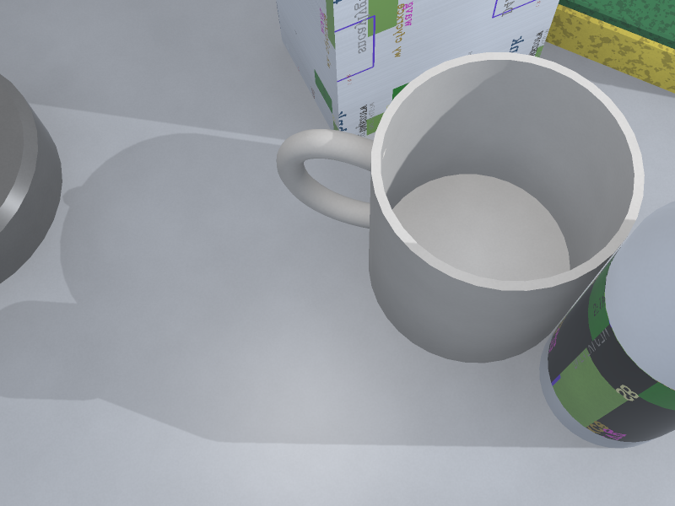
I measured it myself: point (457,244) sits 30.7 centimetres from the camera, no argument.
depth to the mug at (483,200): 31.4 centimetres
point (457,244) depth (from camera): 30.7 centimetres
